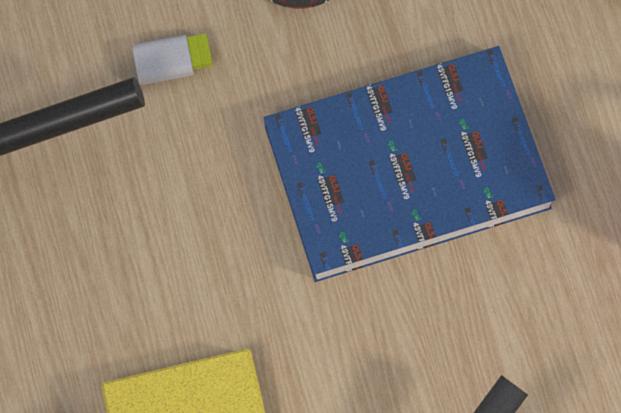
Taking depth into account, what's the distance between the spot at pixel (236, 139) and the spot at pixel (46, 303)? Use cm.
18.1 centimeters
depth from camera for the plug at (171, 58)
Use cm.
125.6 centimeters
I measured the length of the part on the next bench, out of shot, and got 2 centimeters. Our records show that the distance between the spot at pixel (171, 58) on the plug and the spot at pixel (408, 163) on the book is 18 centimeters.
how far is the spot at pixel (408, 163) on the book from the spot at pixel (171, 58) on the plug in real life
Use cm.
18 centimeters
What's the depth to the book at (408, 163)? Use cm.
115.9 centimeters
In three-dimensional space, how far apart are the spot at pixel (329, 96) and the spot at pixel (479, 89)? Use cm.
10.2 centimeters
